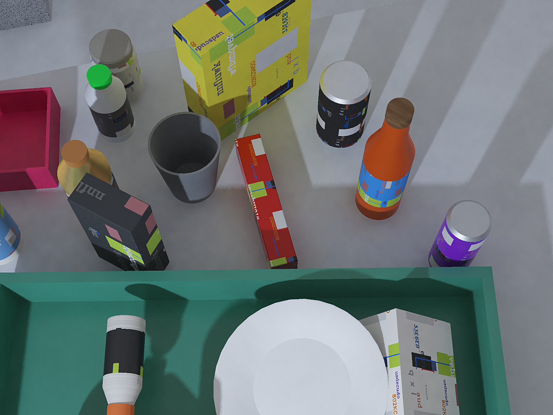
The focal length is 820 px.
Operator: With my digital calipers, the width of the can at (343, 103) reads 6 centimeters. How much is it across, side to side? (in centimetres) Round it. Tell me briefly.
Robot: 6 centimeters wide.
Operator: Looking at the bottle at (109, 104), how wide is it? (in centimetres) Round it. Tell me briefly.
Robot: 5 centimeters wide.
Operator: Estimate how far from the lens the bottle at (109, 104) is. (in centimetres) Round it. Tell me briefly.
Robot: Depth: 100 centimeters.
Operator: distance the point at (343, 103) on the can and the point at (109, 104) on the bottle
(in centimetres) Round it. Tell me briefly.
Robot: Straight line: 28 centimeters.
